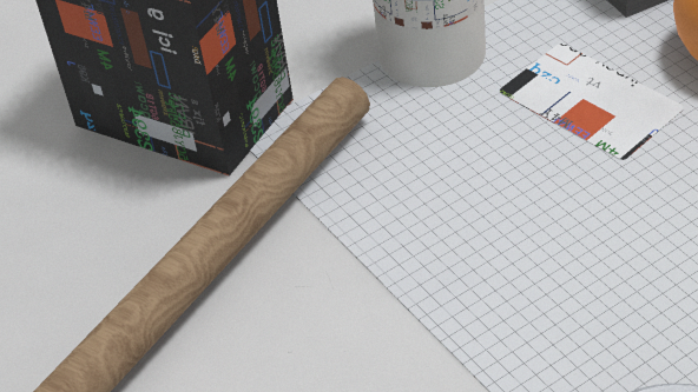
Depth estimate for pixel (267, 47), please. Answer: Around 29.3 inches
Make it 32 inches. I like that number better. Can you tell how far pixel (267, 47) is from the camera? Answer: Around 29.3 inches
